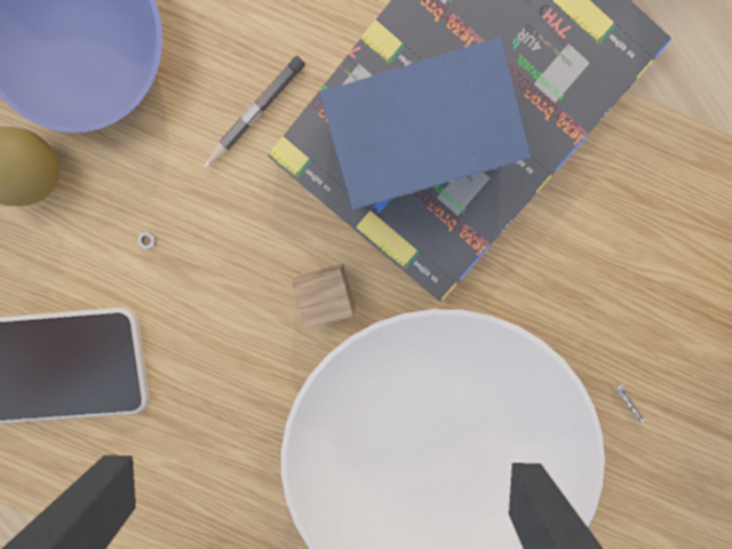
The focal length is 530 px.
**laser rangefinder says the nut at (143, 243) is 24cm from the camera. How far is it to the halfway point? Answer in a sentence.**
That comes to 12cm.

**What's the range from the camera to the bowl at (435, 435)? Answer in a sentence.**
The depth is 24.7cm.

